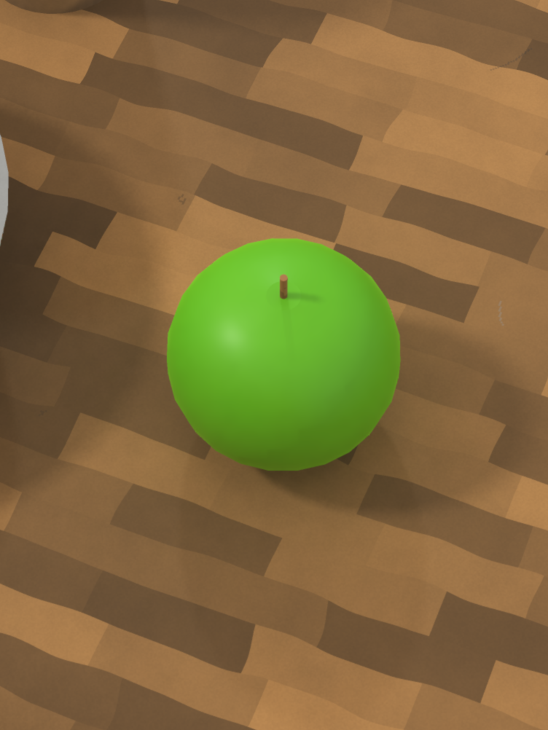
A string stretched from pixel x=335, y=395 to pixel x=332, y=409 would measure 0.5 cm.
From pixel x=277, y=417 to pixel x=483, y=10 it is 23.6 cm.
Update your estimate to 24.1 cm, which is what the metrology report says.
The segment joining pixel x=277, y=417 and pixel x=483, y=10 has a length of 24.1 cm.
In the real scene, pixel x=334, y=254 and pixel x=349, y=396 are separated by 5.1 cm, point to point.
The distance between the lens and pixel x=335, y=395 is 64 cm.
